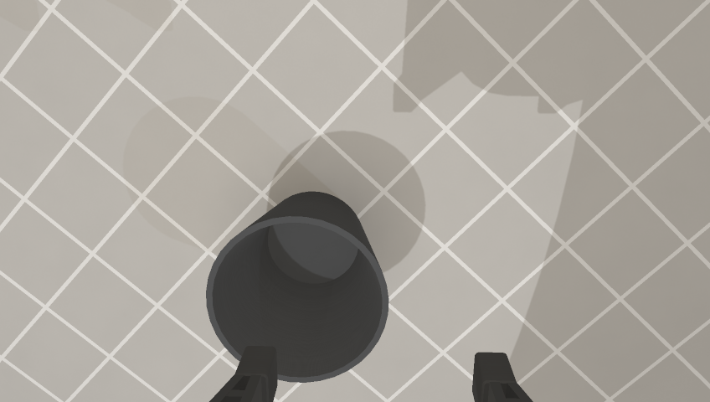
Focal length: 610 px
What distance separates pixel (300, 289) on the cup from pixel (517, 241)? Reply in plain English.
They're about 13.1 centimetres apart.
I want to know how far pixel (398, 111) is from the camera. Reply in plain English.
34 centimetres from the camera.
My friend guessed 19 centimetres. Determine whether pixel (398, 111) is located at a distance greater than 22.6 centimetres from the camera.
Yes
